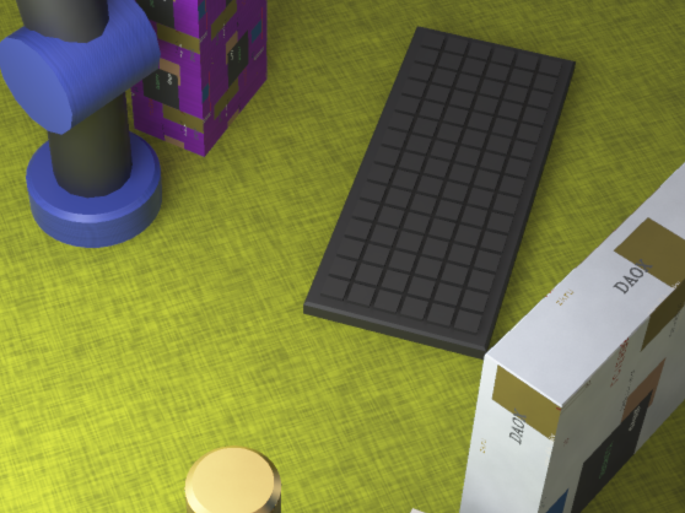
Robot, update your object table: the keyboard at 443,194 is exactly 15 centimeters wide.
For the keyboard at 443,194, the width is 15 centimeters.
